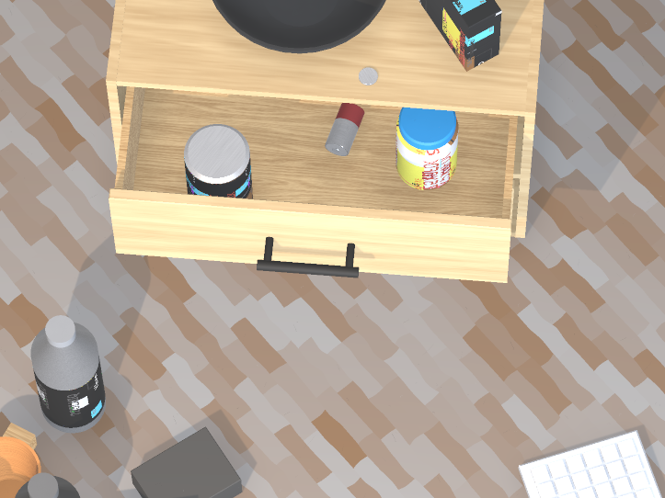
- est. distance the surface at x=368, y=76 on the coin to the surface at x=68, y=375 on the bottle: 0.4 metres
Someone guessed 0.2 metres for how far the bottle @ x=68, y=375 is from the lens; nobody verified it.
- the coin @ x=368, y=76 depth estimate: 4.1 metres
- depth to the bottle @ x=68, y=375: 4.2 metres
